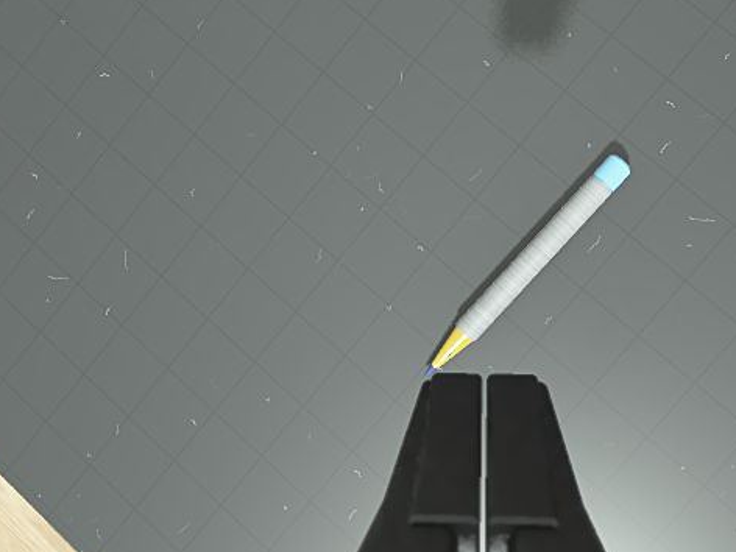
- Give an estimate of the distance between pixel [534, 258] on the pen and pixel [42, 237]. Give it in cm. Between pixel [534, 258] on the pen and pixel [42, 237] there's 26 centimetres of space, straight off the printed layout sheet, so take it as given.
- 26 centimetres.
